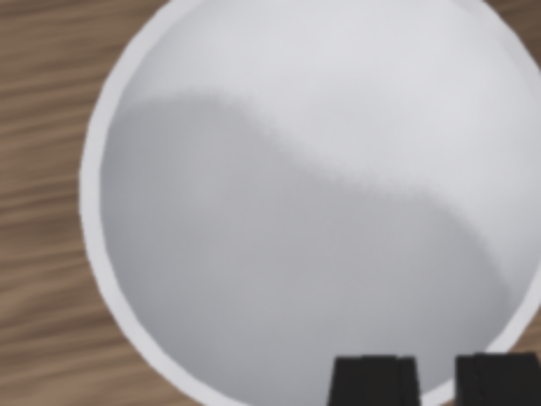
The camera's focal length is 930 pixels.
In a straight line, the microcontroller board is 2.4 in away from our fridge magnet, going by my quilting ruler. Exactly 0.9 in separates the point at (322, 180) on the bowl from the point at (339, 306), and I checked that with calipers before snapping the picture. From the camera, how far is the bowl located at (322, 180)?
Around 6.5 in

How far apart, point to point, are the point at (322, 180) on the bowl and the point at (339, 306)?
0.9 in

